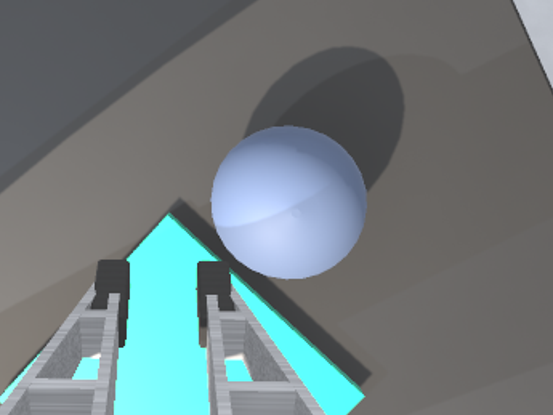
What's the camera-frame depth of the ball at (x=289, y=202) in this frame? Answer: Depth: 22.3 centimetres.
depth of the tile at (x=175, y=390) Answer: 27.9 centimetres.
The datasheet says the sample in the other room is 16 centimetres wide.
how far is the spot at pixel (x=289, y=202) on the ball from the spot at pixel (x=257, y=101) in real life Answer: Close to 6.7 centimetres.
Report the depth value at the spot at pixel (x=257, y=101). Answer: Close to 27.3 centimetres.
